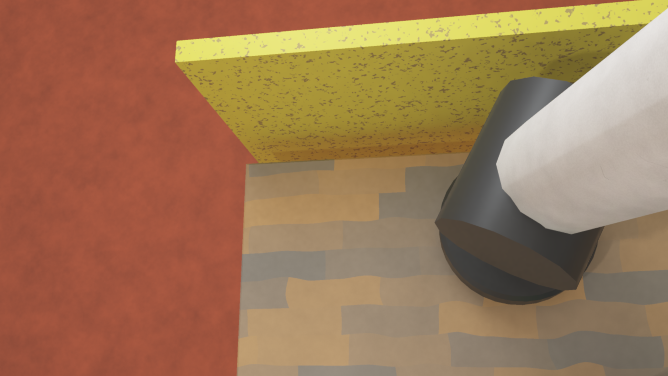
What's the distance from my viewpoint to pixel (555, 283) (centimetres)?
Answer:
45 centimeters
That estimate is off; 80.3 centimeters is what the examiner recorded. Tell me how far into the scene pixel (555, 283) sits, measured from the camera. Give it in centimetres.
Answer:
80.3 centimeters
